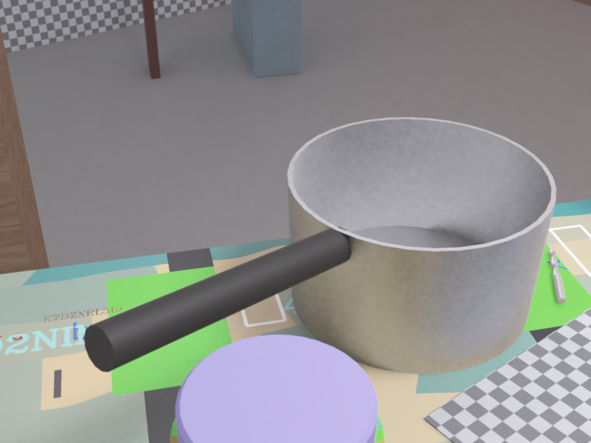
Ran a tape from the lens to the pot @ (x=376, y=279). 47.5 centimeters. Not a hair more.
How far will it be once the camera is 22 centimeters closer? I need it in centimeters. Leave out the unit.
25.5
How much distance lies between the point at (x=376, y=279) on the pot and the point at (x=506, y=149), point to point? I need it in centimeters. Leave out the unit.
16.1
